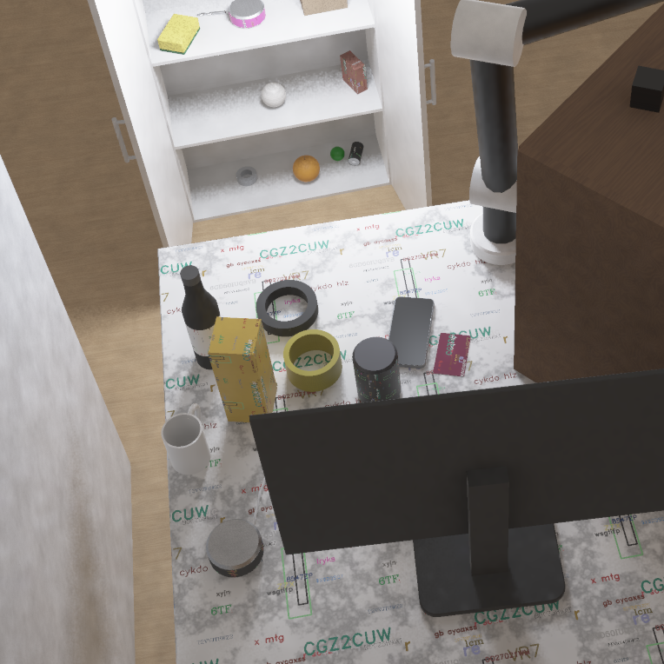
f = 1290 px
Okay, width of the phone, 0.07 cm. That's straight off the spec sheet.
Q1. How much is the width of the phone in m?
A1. It looks closer to 0.07m, so I'd double-check that 0.07 cm.

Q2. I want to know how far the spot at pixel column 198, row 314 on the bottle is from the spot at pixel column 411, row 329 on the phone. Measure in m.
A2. ~0.38m

